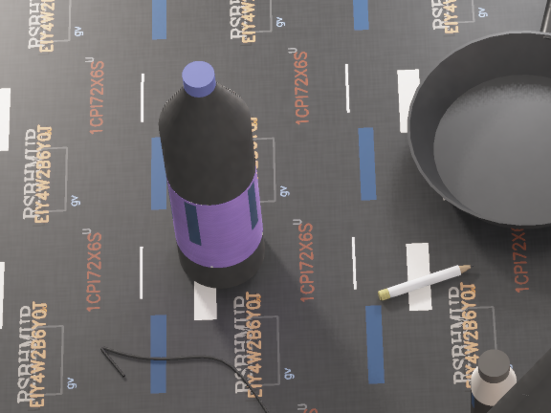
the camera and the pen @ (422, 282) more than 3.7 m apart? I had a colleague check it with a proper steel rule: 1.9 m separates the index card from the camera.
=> No.
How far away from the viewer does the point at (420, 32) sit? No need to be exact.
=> The distance from the camera to the point at (420, 32) is 3.1 m.
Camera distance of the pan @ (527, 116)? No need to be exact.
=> The camera is separated from the pan @ (527, 116) by 3.1 m.
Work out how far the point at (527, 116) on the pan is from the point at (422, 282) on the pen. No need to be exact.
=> The Euclidean distance from the point at (527, 116) on the pan to the point at (422, 282) on the pen measures 0.2 m.
